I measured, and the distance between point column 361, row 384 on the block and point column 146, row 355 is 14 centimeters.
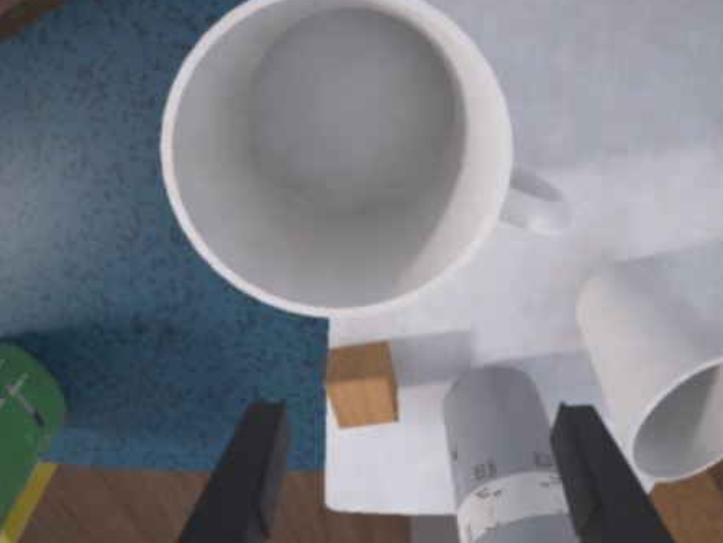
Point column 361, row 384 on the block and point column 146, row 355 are 14 centimeters apart.
